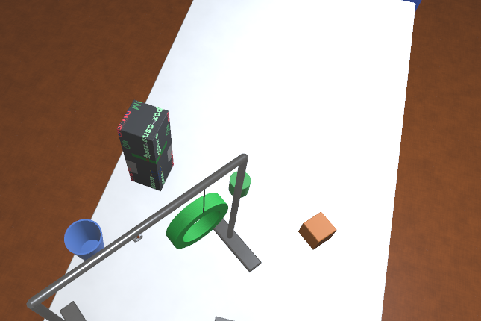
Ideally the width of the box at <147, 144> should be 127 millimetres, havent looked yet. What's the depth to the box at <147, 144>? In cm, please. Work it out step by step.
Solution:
Real size ≈ 9.7 cm
Opposite edges: (122, 147), (171, 143)
Size in the image = √((171 - 122)² + (147 - 143)²) = 49 px
Focal length ≈ 430 px
Distance from the camera = focal length · real size / size in the image = 430 · 9.7 / 49 = 85.1 cm
